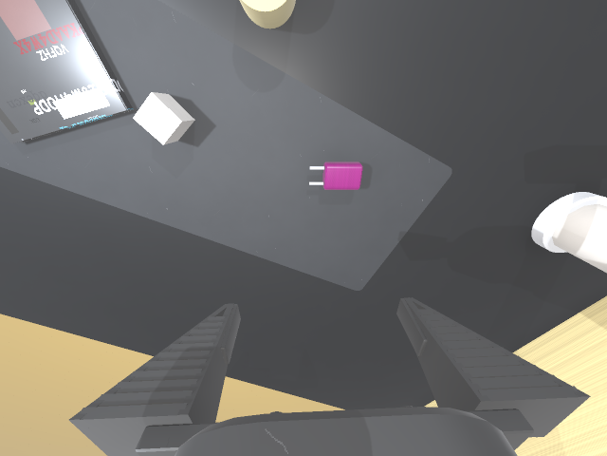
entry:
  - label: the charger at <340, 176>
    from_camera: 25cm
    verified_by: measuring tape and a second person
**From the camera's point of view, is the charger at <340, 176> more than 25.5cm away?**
no

